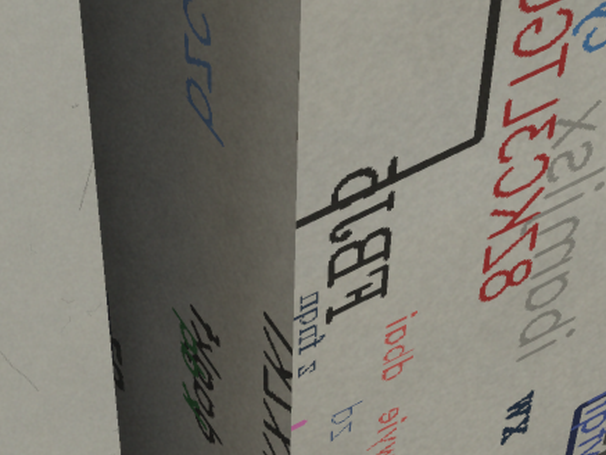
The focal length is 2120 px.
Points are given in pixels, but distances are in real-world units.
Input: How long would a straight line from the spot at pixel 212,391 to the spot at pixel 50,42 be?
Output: approx. 55 millimeters
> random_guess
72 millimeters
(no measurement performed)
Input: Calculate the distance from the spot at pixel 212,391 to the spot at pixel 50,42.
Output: approx. 55 millimeters
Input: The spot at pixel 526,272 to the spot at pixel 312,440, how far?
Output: approx. 21 millimeters
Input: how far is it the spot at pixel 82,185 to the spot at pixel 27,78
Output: approx. 13 millimeters
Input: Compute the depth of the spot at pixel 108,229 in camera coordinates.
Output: approx. 189 millimeters
